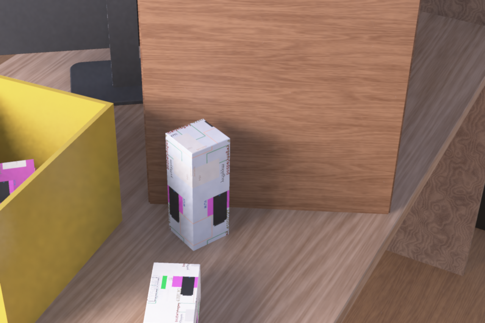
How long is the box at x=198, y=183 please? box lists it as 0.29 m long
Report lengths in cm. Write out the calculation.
True span ≈ 29.0 cm (as stated)
So the length is 29.0 cm.
